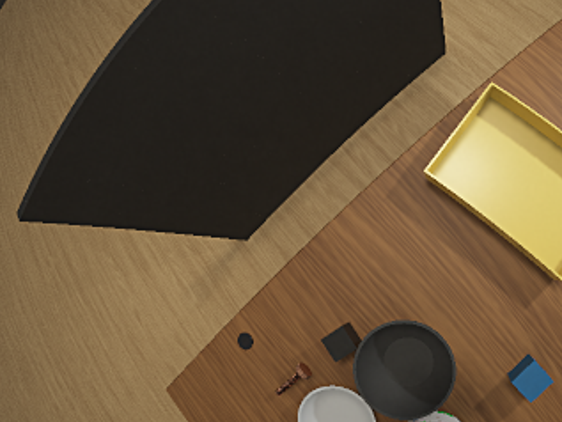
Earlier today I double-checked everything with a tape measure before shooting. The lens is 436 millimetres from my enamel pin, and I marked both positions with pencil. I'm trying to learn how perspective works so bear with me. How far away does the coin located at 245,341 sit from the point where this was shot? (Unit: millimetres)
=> 430 millimetres
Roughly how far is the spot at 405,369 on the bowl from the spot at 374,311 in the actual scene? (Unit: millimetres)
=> 68 millimetres
